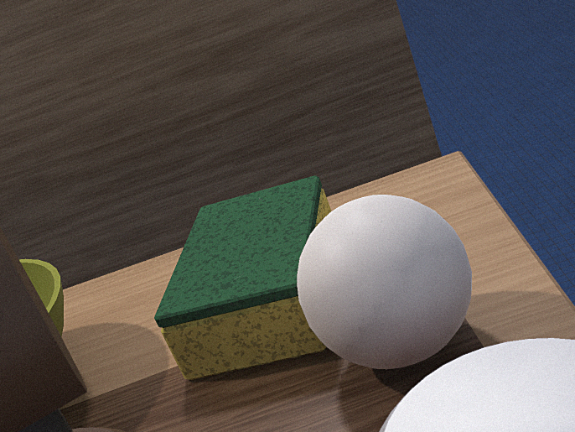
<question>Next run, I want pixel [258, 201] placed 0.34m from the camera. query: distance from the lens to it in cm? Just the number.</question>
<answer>40.7</answer>
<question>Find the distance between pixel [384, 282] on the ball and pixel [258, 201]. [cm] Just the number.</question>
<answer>14</answer>
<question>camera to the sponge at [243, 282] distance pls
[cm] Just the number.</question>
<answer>34</answer>
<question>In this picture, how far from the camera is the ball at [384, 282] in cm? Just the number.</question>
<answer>27.8</answer>
